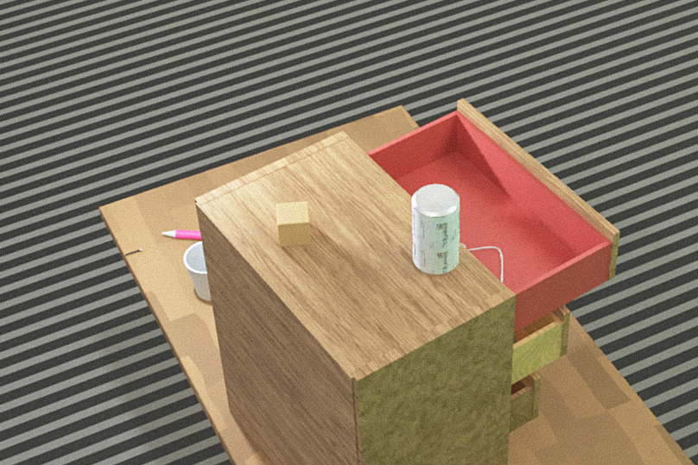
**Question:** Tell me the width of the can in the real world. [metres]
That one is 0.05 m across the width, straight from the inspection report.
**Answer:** 0.05 m.

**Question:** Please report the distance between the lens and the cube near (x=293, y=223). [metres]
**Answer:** Roughly 1.65 m.

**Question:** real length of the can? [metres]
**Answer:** Roughly 0.1 m.

